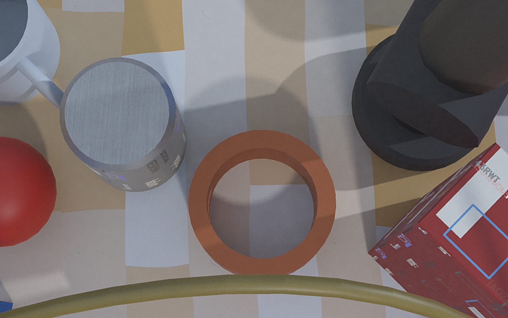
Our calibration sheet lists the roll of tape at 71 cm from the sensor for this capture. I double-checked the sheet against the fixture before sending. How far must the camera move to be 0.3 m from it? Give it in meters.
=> 0.41 m
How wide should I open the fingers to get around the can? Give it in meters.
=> about 0.073 m
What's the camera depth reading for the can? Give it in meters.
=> about 0.64 m
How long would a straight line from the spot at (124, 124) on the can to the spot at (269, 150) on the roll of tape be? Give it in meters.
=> about 0.117 m
